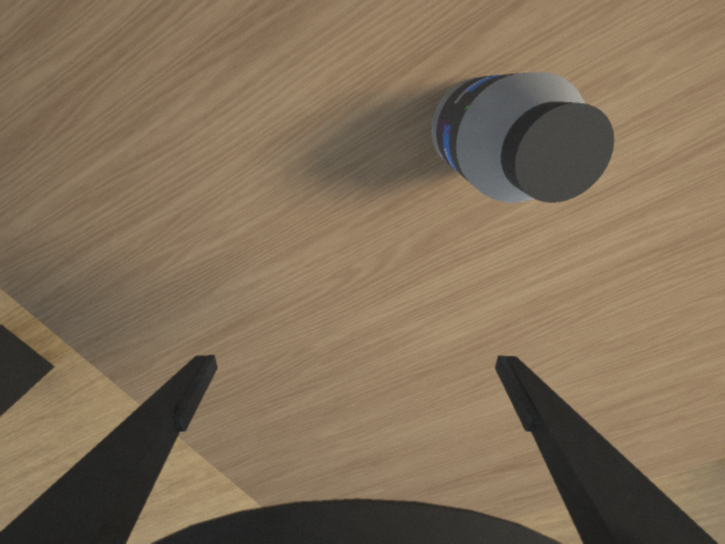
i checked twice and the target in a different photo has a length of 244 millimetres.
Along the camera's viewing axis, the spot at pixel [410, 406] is 300 millimetres out.
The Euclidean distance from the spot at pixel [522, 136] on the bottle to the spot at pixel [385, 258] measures 136 millimetres.
